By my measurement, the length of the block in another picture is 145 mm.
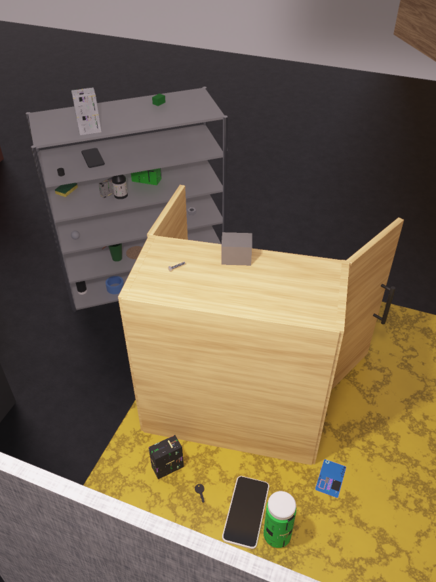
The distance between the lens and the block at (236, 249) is 1156 mm.
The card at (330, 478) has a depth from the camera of 1339 mm.
